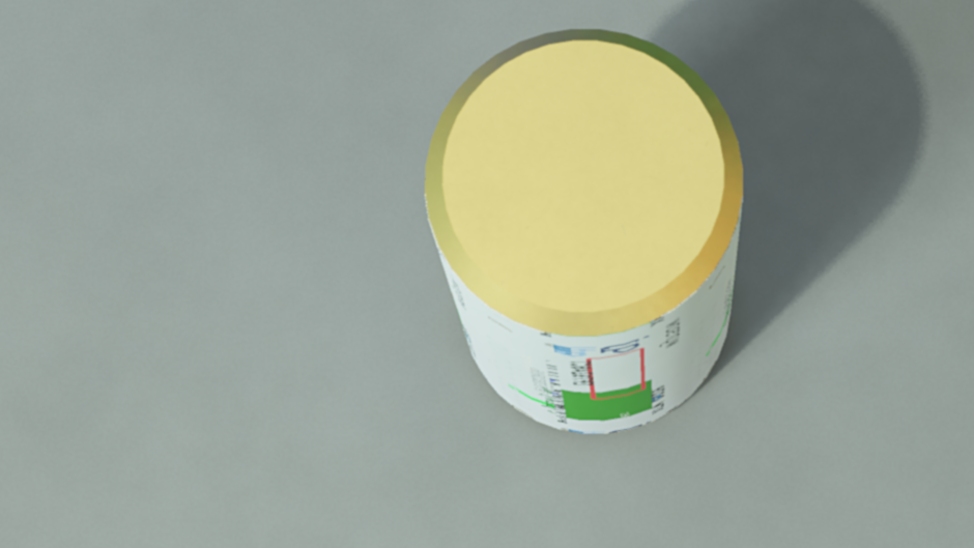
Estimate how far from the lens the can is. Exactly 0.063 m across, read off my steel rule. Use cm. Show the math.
Actual size ≈ 6.3 cm (given)
Opposite edges: (432, 231), (738, 231)
Size in the image = 738 − 432 = 306 px
Focal length ≈ 2830 px
Depth = focal length × actual size / size in the image = 2830 × 6.3 / 306 = 58.3 cm
